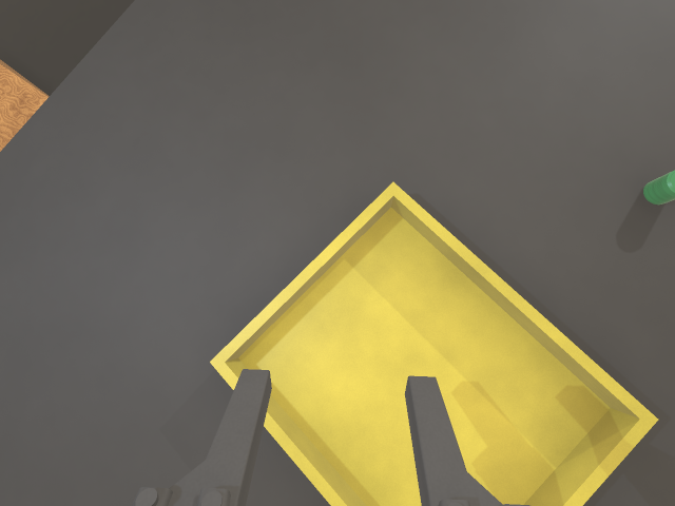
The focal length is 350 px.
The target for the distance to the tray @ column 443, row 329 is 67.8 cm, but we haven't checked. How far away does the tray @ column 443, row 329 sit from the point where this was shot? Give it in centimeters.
Approximately 24 cm.
